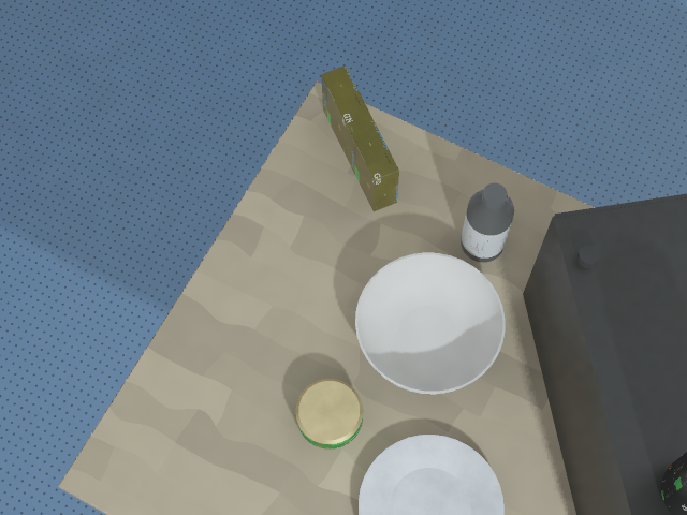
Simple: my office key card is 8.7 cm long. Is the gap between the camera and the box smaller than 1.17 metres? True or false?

False

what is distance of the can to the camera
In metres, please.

Somewhere near 1.36 metres.

